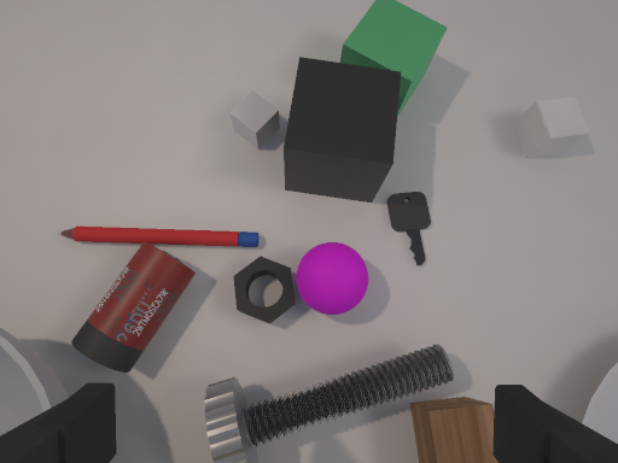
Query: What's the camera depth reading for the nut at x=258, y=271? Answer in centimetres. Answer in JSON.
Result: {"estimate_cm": 22.6}
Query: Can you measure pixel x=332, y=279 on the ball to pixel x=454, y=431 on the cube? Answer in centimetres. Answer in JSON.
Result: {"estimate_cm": 9.2}
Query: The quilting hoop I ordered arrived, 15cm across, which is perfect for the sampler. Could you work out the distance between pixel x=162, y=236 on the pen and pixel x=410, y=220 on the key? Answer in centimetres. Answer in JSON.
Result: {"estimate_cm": 15.1}
